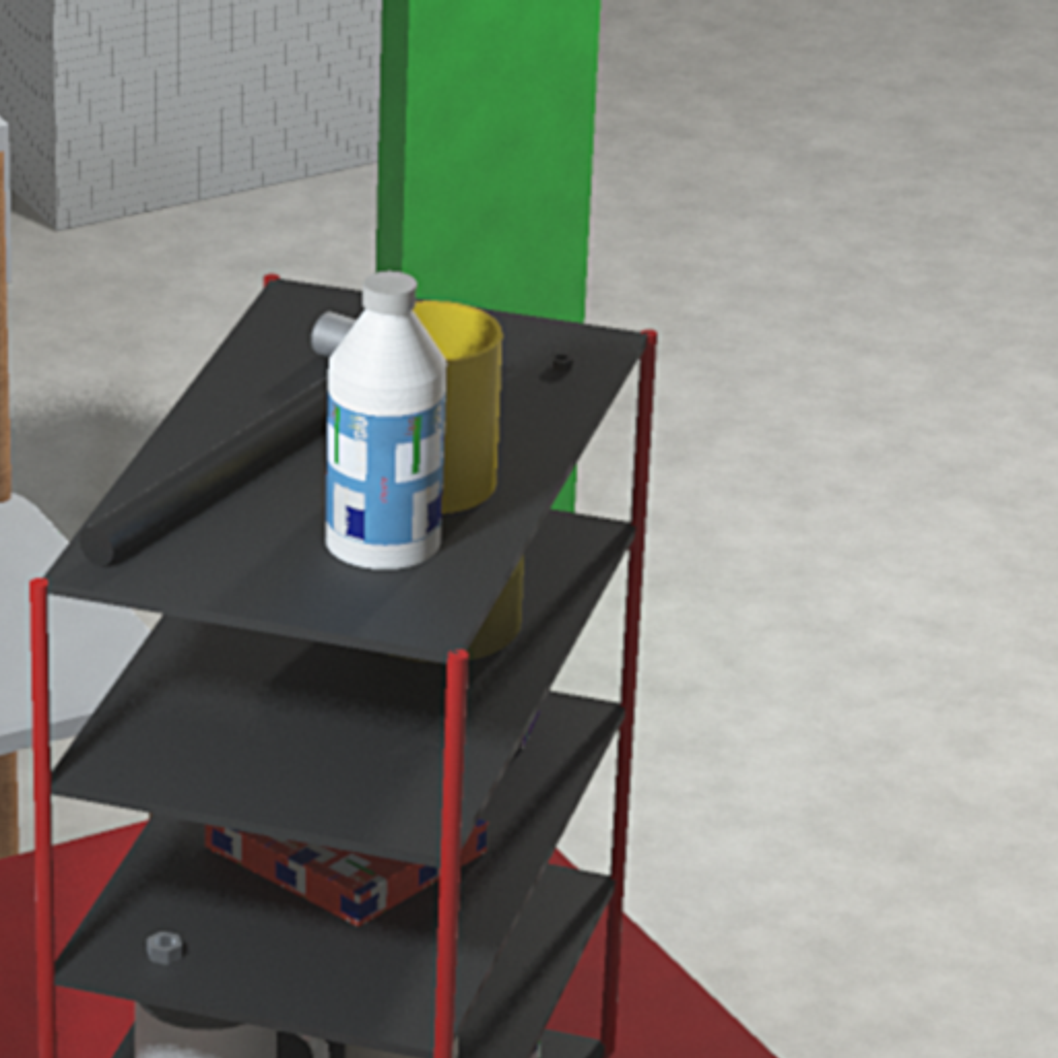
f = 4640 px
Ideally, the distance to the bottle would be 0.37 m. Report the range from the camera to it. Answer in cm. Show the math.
Actual span ≈ 17.5 cm
Endpoints: (383, 568), (389, 273)
Apparent span = sqrt((389 - 383)^2 + (568 - 273)^2) = 295 px
Depth = focal length * actual span / apparent span = 4640 * 17.5 / 295 = 275.3 cm
